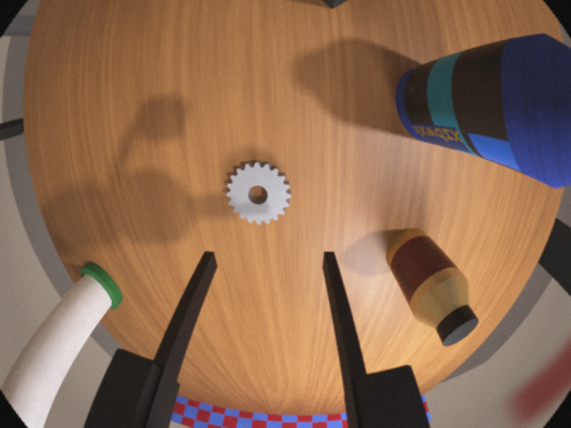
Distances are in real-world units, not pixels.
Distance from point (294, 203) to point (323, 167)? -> That's roughly 37 millimeters.
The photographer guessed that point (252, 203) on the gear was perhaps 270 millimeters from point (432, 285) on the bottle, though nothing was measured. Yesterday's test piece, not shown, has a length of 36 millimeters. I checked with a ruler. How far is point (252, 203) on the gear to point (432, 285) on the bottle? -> Close to 145 millimeters.
